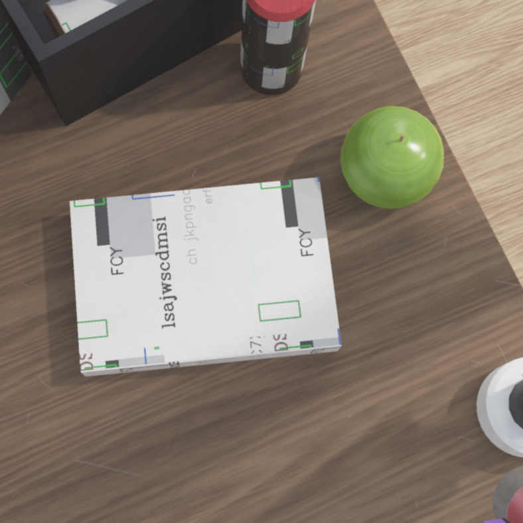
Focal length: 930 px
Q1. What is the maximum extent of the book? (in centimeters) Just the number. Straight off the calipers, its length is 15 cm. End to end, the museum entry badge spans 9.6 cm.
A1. 15

